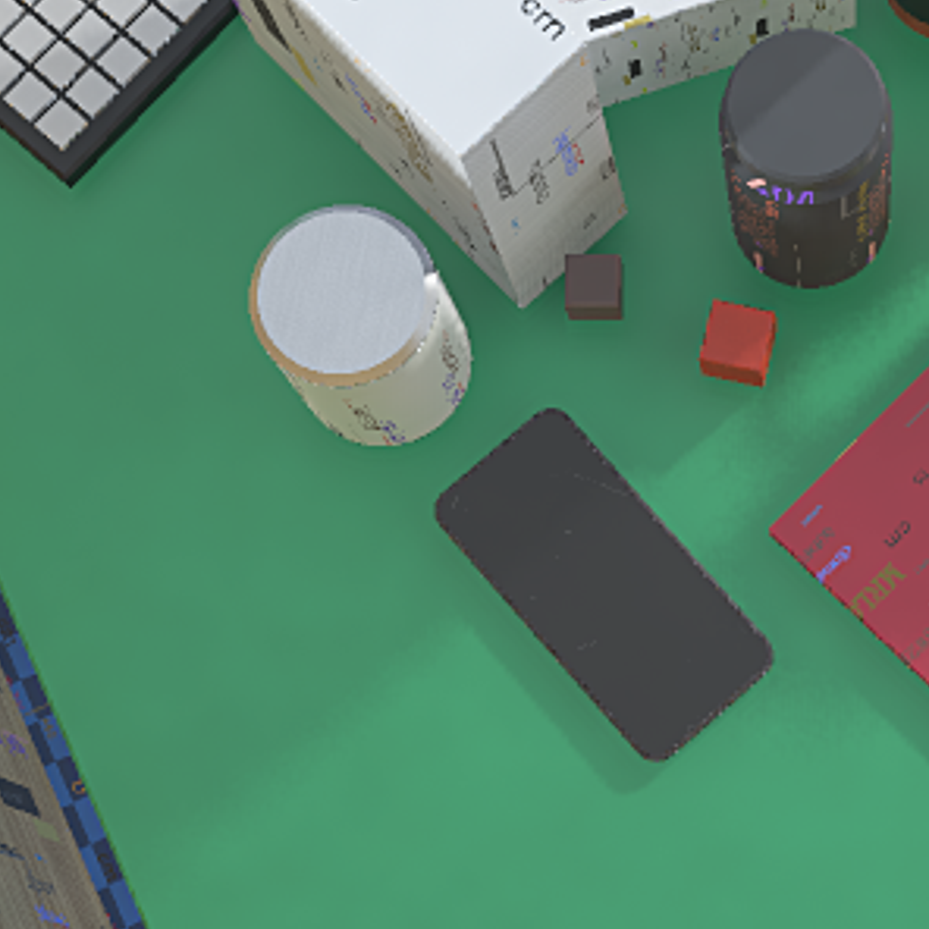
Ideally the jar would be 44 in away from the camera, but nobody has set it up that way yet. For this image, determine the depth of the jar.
43 in

